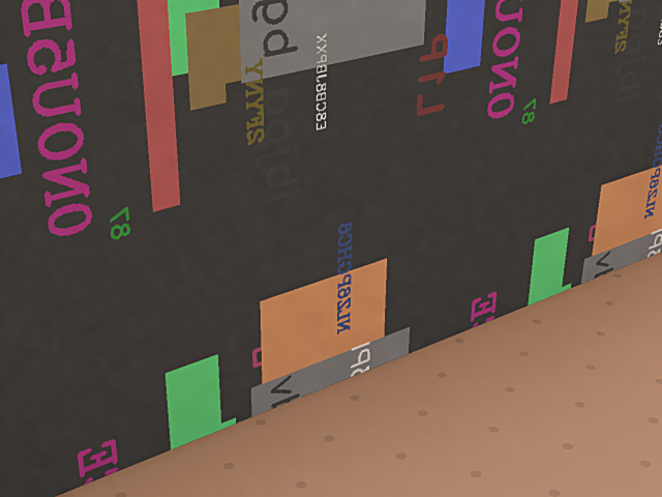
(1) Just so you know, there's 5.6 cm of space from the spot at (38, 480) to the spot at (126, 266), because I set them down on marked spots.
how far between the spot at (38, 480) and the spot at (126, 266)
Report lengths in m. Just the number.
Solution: 0.056
